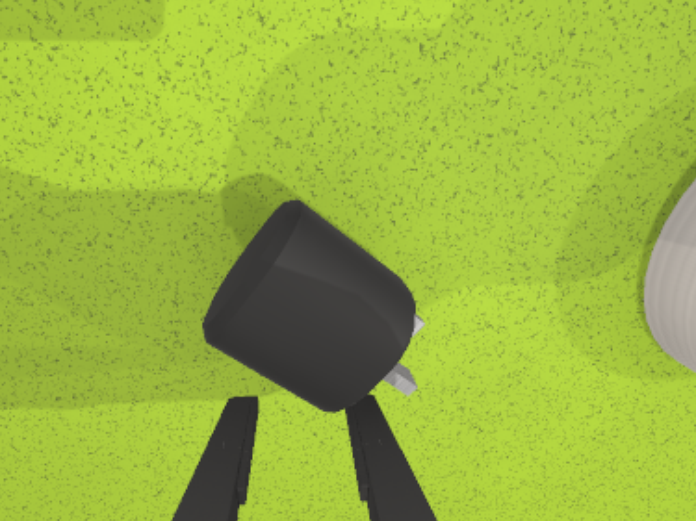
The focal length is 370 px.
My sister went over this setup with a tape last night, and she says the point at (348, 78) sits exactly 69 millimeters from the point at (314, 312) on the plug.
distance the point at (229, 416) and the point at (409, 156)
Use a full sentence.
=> Measured in 3D, the distance from the point at (229, 416) to the point at (409, 156) is 94 millimeters.
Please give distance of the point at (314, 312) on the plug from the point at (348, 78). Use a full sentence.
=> A string stretched from the point at (314, 312) on the plug to the point at (348, 78) would measure 69 millimeters.
